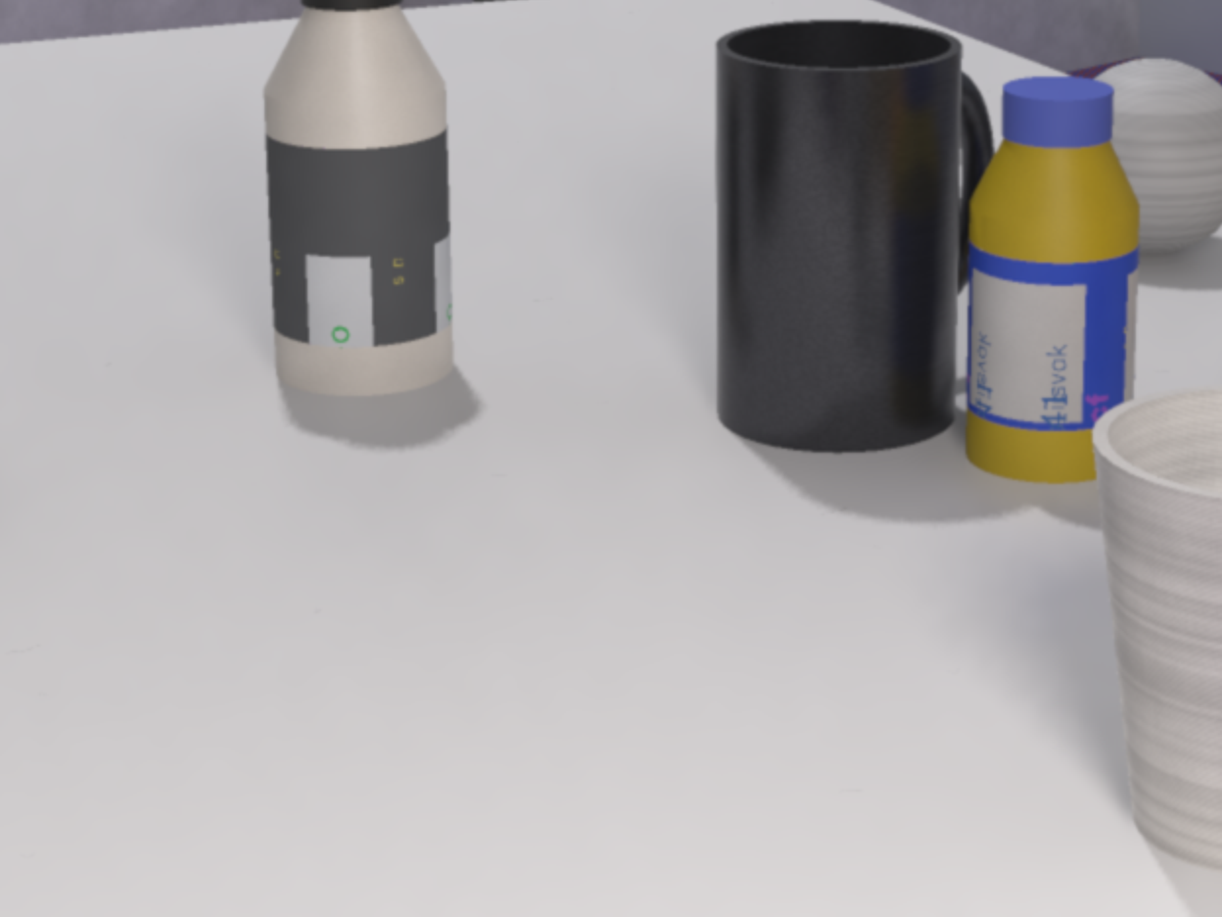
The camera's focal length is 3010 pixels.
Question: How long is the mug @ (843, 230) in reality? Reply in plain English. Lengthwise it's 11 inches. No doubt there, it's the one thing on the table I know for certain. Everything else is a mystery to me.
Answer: Along its longest axis, the mug @ (843, 230) measures 11 inches.

